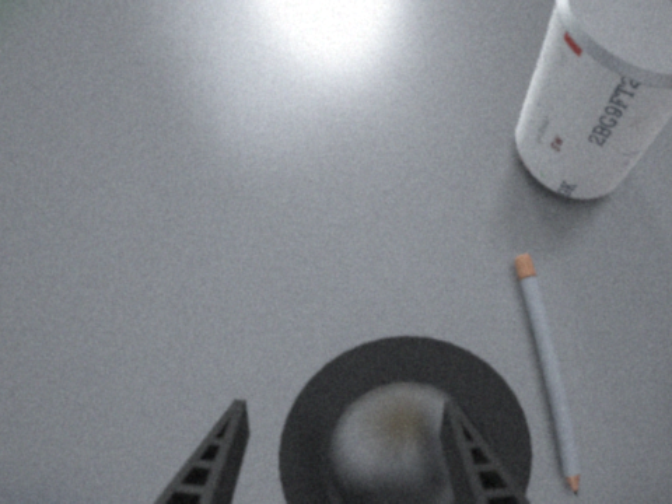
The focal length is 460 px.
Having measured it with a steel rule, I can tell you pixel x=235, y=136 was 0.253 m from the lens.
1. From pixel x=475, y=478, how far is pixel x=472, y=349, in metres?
around 0.104 m
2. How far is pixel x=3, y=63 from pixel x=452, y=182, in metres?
around 0.413 m
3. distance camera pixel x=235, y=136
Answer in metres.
0.253 m
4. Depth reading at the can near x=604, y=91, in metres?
around 0.141 m
